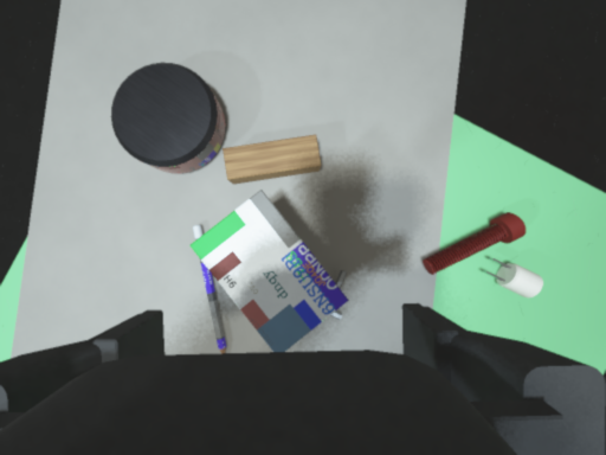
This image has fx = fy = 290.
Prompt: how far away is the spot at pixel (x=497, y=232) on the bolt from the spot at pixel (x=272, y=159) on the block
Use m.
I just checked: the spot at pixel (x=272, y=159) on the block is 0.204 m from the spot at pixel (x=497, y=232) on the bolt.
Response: 0.204 m

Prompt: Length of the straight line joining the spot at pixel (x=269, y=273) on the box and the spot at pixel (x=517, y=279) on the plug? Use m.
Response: 0.213 m

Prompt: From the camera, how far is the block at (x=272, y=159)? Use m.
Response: 0.241 m

